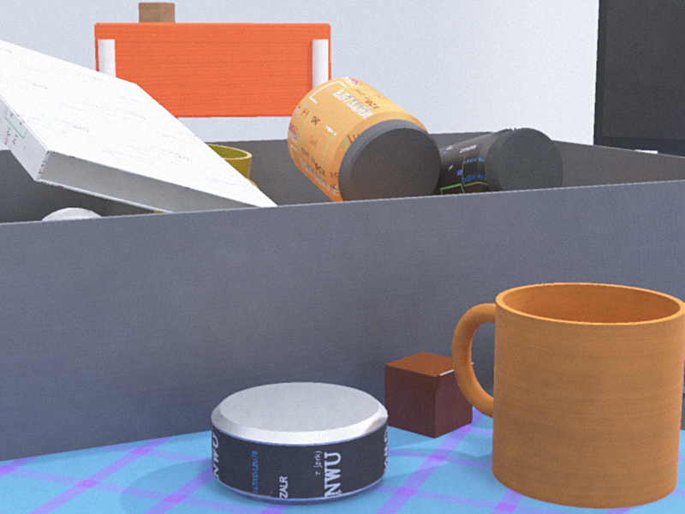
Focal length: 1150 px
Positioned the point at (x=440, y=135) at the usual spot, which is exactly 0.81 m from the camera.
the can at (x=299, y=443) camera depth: 0.378 m
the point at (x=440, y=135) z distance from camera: 0.81 m
